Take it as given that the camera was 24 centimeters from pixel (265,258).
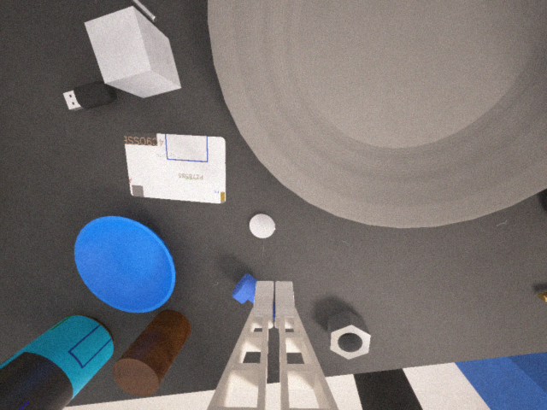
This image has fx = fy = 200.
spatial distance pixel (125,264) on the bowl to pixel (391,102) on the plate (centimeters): 35
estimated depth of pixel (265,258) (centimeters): 24
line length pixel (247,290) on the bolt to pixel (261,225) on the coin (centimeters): 7
